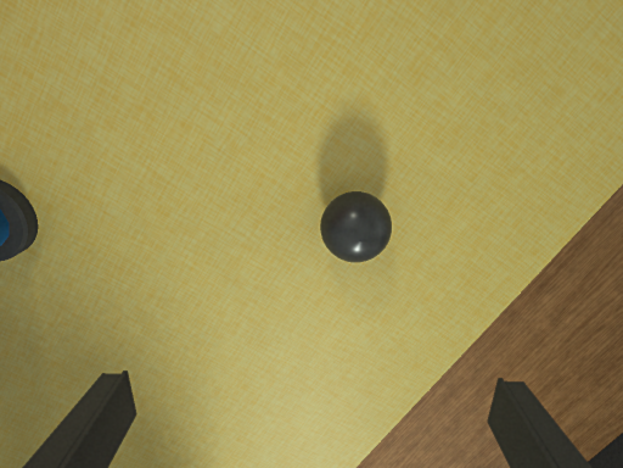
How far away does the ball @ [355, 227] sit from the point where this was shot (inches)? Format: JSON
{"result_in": 14.1}

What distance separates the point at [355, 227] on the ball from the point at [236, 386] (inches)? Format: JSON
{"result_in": 11.6}

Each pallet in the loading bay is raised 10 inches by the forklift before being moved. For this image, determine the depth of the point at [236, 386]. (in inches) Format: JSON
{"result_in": 20}

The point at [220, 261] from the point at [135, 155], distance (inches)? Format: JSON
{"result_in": 5.7}

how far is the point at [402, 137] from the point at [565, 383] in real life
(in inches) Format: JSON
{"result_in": 68.8}

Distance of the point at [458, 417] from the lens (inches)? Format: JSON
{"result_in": 66}

